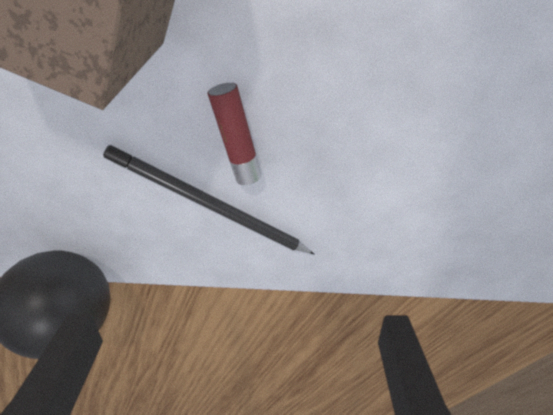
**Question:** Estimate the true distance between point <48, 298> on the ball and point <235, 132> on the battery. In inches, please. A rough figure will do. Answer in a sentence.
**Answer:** A string stretched from point <48, 298> on the ball to point <235, 132> on the battery would measure 6 inches.

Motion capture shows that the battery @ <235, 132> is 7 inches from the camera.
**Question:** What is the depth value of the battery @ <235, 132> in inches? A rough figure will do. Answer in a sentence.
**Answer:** In camera coordinates, the battery @ <235, 132> has a depth of 7 inches.

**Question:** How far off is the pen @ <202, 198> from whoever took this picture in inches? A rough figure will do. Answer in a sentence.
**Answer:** The camera sees the pen @ <202, 198> at a depth of 8 inches.

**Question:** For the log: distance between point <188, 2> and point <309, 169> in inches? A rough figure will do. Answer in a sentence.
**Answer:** A string stretched from point <188, 2> to point <309, 169> would measure 4 inches.

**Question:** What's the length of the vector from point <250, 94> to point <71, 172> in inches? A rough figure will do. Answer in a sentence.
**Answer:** The distance from point <250, 94> to point <71, 172> is 5 inches.

